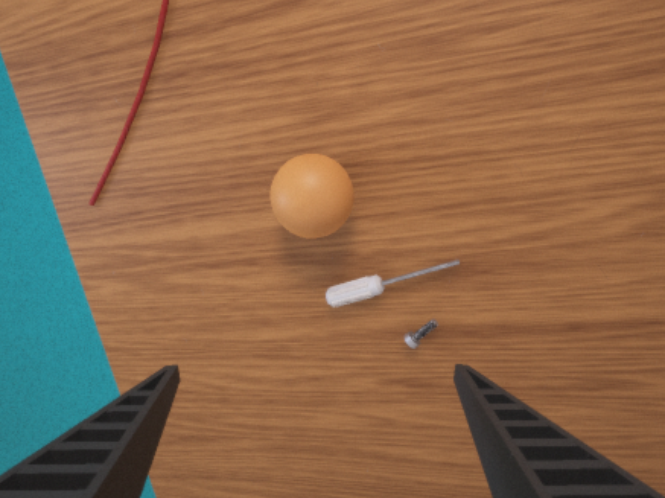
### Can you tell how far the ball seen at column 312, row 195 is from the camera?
0.331 m

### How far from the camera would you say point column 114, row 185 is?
0.446 m

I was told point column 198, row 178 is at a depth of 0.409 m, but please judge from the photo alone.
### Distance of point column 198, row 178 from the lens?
0.421 m

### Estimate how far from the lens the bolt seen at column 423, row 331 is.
0.4 m

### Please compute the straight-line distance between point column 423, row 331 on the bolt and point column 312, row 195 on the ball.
0.163 m

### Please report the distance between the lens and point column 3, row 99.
1.265 m

